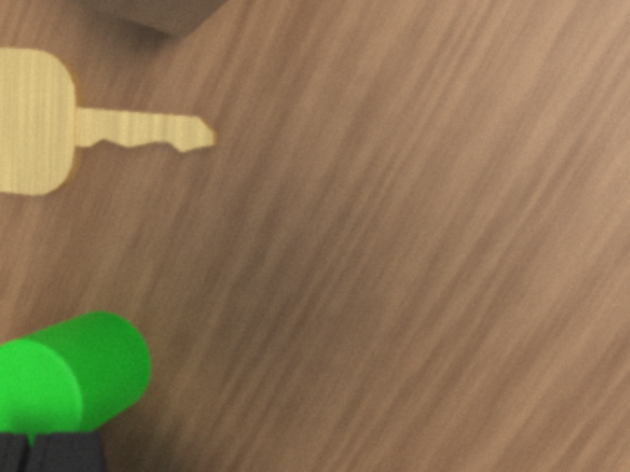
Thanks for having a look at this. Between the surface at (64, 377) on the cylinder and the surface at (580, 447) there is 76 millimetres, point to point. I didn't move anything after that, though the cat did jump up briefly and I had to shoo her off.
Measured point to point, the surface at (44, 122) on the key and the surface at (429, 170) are 64 millimetres apart.
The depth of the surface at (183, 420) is 135 millimetres.
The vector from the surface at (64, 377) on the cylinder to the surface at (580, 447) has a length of 76 millimetres.
